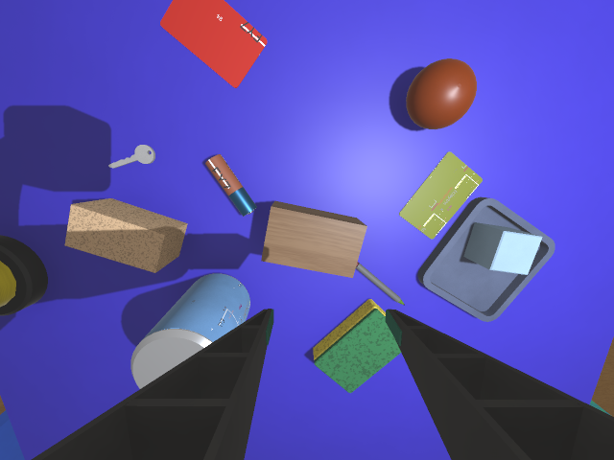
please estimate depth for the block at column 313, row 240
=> 23.5cm.
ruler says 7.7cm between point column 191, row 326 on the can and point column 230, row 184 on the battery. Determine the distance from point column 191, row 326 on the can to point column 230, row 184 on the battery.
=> 7.7cm.
